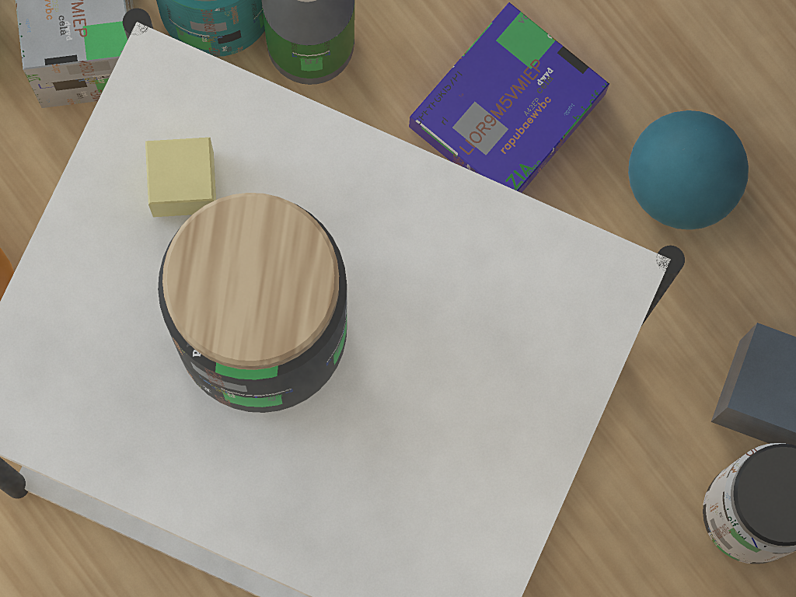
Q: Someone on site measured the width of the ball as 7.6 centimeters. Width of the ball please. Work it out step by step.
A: Physical span = 7.6 cm (your figure)
There's nothing to calculate: the width is 7.6 cm.
